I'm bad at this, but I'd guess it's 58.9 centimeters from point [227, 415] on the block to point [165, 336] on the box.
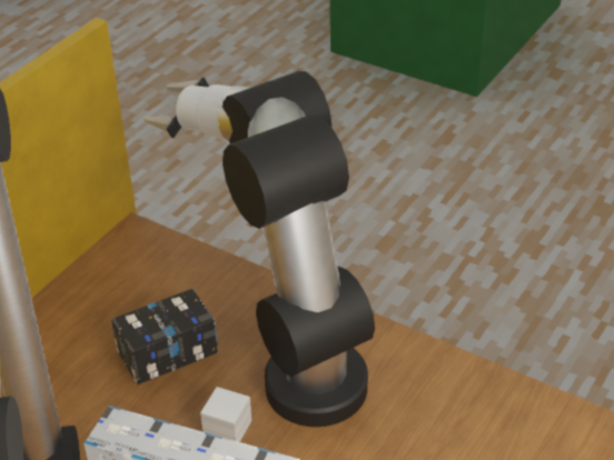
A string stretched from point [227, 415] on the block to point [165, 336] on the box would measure 15.1 centimeters.
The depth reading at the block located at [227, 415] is 142.6 centimeters.
